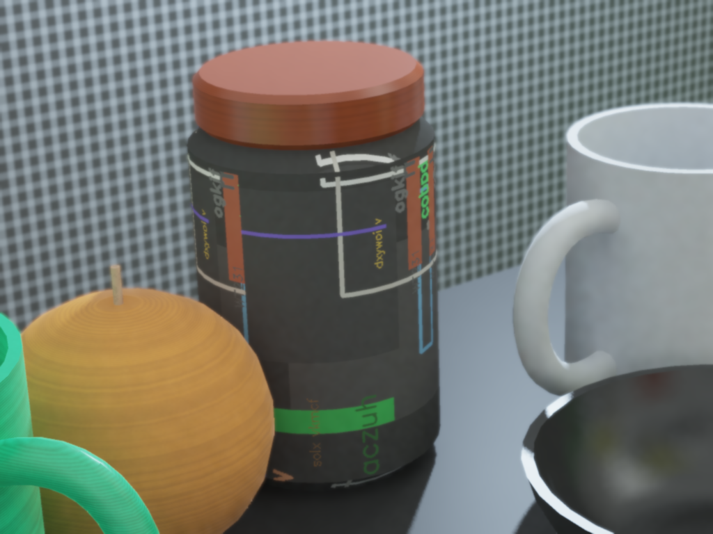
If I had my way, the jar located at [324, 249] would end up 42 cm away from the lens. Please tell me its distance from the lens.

43.9 cm.

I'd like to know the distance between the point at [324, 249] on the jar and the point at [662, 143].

14.3 cm.

